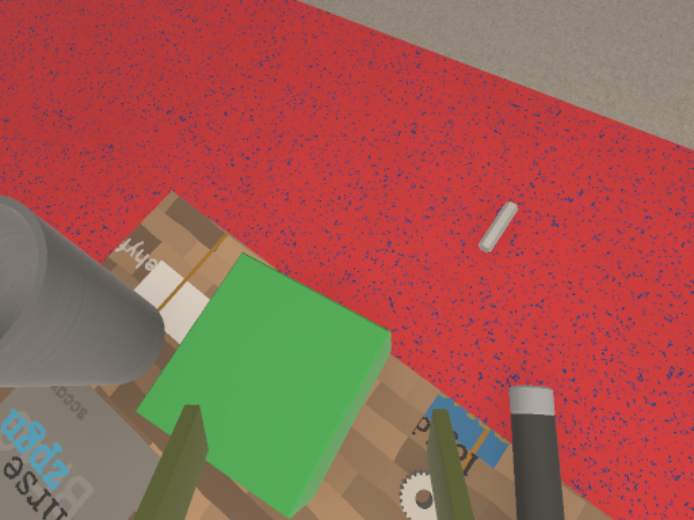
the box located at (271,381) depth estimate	170mm
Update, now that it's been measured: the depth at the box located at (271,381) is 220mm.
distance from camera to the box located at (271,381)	220mm
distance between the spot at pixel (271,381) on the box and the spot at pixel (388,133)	213mm
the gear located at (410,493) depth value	235mm
